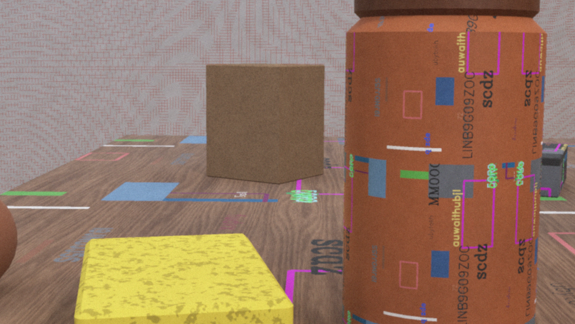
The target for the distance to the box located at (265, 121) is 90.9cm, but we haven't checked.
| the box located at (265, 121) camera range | 65cm. |
